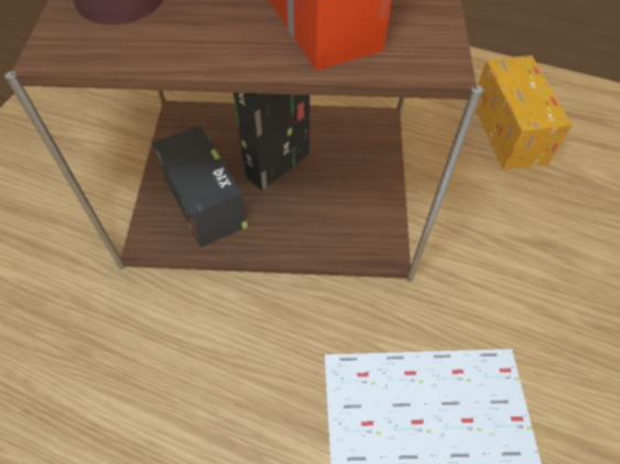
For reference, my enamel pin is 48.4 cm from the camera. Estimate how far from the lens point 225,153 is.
approximately 74.2 cm

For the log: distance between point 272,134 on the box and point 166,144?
approximately 13.1 cm

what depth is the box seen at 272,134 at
approximately 64.2 cm

